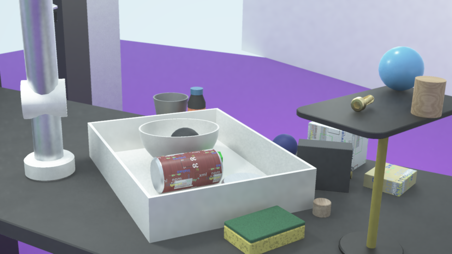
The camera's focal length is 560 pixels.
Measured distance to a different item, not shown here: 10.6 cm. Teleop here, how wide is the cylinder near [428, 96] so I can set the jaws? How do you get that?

Distance from the camera ~ 71.9 cm
Edge pixels: (412, 94), (443, 98)
Size in the image = sqrt((443 - 412)**2 + (98 - 94)**2) = 31 px
True size = distance from the camera * size in the image / focal length = 71.9 * 31 / 560 = 4.0 cm
